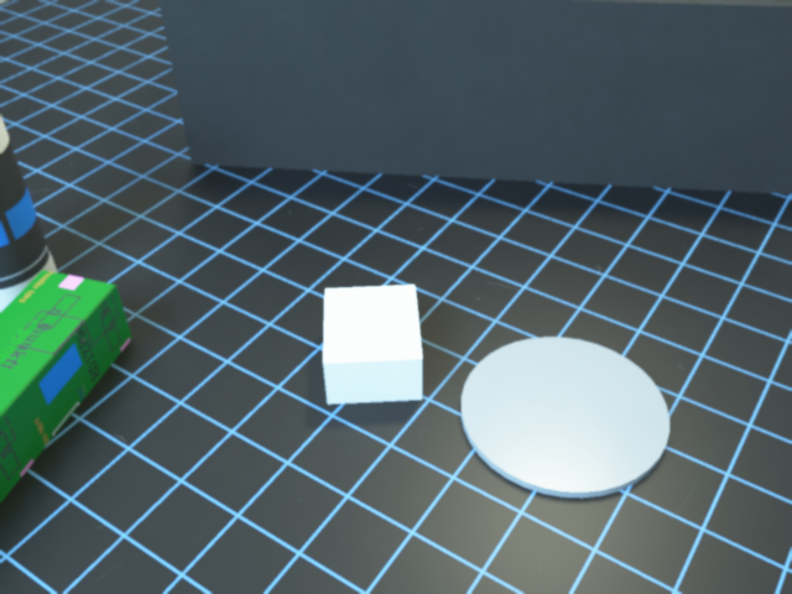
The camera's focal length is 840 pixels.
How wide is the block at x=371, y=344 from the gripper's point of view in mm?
45 mm

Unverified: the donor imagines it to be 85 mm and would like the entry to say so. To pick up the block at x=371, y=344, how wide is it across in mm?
45 mm

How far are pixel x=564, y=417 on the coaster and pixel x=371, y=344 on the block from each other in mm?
96 mm

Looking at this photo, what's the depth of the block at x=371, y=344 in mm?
397 mm

